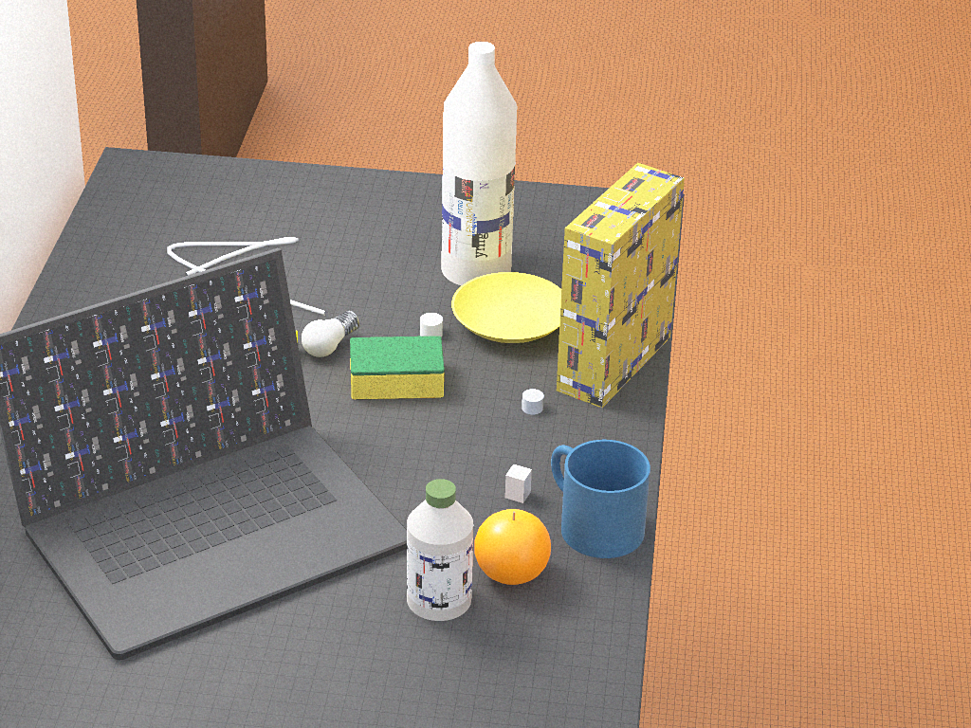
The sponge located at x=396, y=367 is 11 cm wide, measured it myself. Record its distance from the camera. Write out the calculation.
Real size ≈ 11.0 cm (your figure)
Edges: (351, 368), (443, 366)
Size in pixels = √((443 − 351)² + (368 − 366)²) = 92 px
Focal length ≈ 2190 px
Depth = focal length × real size / size in pixels = 2190 × 11.0 / 92 = 261.8 cm
